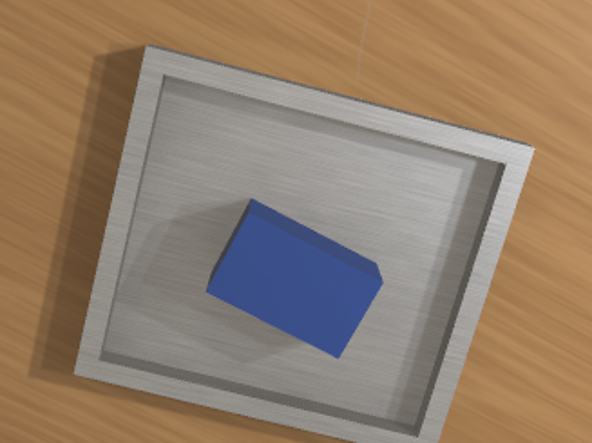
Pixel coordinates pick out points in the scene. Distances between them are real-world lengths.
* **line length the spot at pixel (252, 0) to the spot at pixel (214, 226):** 6.9 centimetres.
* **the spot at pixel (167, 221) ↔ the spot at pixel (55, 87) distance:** 5.3 centimetres.
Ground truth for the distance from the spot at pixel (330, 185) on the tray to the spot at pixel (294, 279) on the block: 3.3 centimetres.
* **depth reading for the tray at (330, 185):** 27.9 centimetres.
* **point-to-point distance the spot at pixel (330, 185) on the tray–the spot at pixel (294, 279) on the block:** 3.3 centimetres.
